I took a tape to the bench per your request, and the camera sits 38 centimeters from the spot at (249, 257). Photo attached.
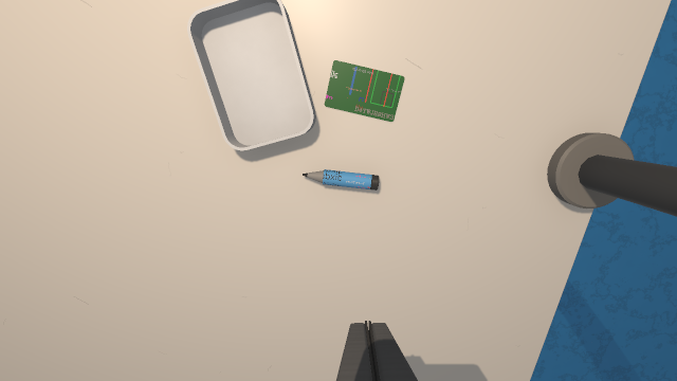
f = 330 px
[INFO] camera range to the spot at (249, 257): 38 centimeters
